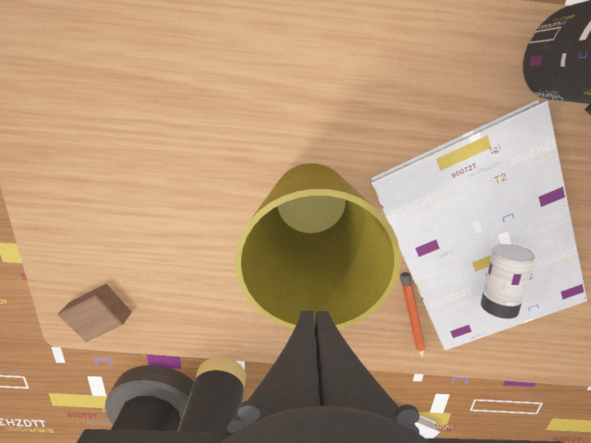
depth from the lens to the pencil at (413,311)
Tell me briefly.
Estimated at 281 millimeters.
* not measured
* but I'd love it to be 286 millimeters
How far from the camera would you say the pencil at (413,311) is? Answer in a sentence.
Its depth is about 281 millimeters.
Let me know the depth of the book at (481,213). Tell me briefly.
Depth: 242 millimeters.
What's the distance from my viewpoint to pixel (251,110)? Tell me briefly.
Looks like 223 millimeters.
